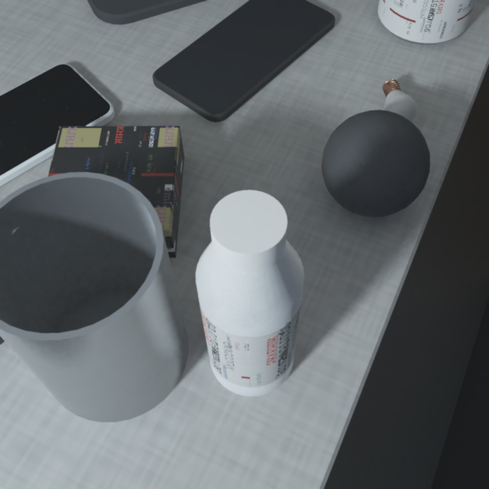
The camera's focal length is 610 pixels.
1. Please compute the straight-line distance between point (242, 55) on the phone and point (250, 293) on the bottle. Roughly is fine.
About 0.28m.
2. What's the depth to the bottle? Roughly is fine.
0.25m or so.
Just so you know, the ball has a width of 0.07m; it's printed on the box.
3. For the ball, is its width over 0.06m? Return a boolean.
True
